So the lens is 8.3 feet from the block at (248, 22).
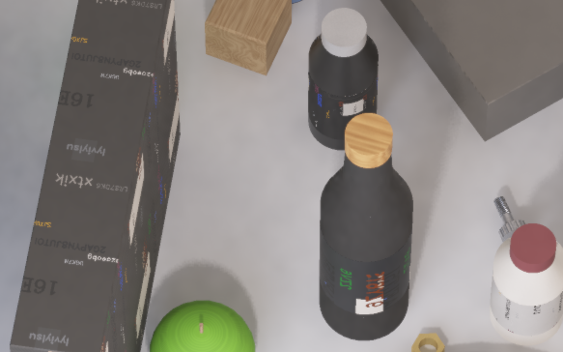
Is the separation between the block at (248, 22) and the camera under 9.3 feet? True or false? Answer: True
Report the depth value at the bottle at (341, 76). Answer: Roughly 8.1 feet
